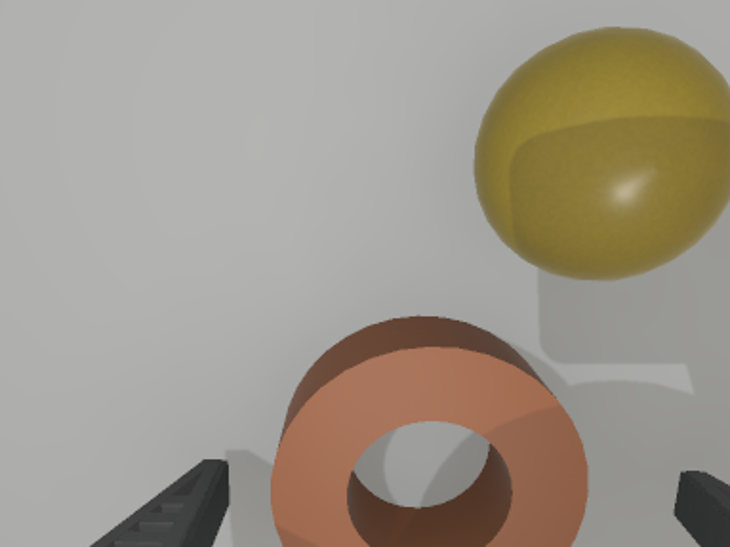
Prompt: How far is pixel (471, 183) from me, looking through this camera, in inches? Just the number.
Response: 4.4

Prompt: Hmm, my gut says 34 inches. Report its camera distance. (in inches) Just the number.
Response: 4.4

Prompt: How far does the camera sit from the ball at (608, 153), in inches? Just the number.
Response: 2.9

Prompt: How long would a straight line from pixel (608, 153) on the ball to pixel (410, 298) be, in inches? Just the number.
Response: 2.1

